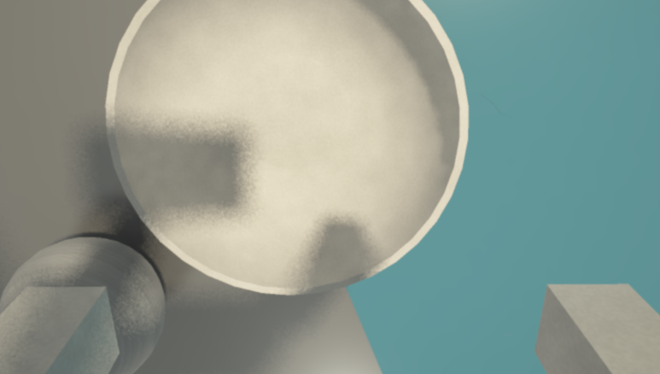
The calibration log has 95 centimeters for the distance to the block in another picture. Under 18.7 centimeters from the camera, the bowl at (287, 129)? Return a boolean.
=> False
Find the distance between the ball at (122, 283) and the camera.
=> 20.4 centimeters.
